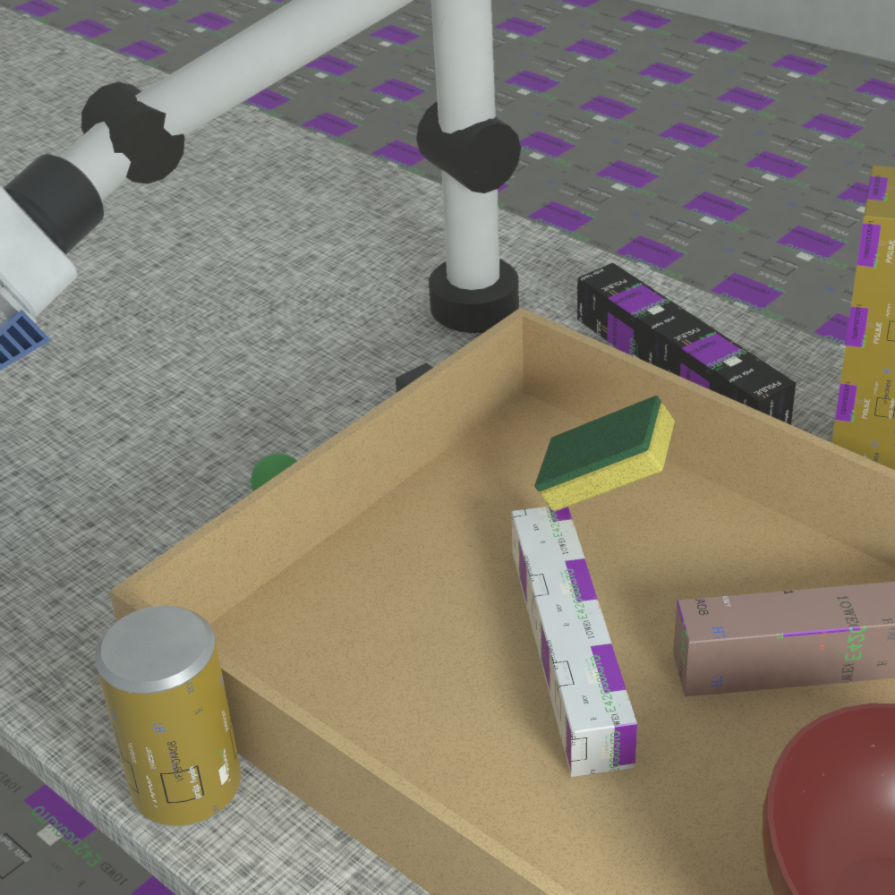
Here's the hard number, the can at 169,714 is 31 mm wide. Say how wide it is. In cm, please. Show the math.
Physical size ~ 3.1 cm (your figure)
No estimate is needed, so the answer is 3.1 cm.
